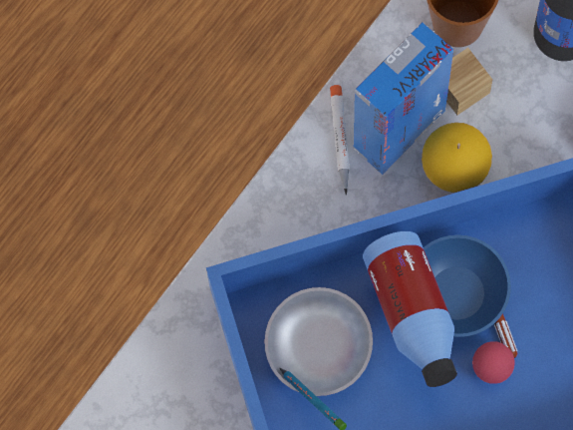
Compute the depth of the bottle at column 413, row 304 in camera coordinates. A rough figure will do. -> The camera is 7 ft from the bottle at column 413, row 304.
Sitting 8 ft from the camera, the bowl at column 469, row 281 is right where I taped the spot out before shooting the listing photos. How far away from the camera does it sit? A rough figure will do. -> 8 ft, going by the figure you gave.
